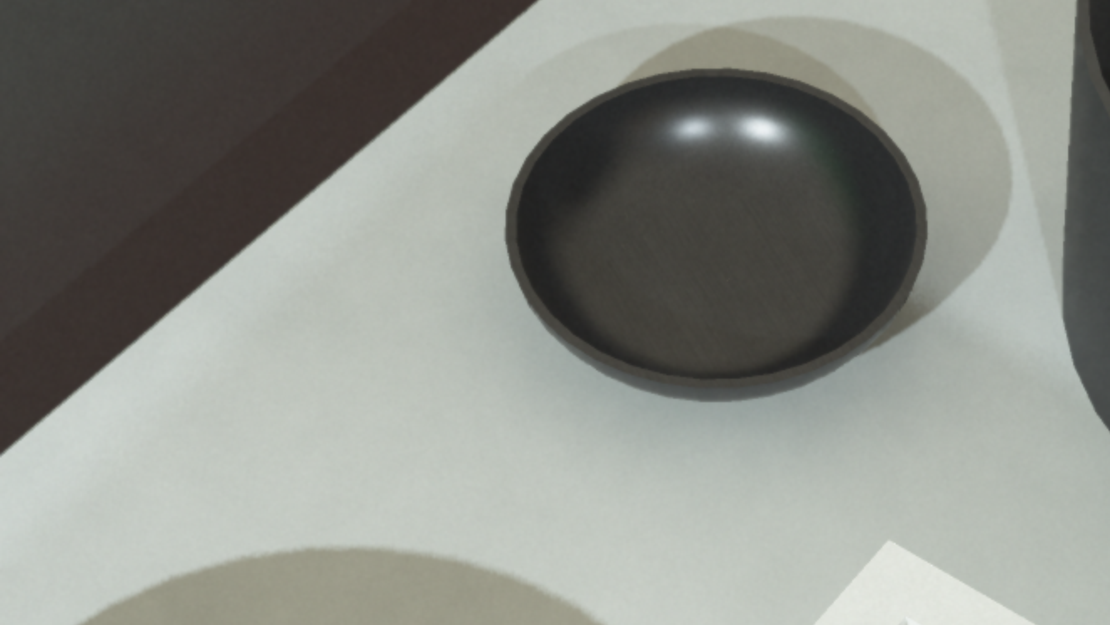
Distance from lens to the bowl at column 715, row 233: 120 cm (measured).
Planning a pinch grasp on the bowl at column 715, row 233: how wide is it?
Approx. 11 cm.
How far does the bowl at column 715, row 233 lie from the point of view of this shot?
120 cm.
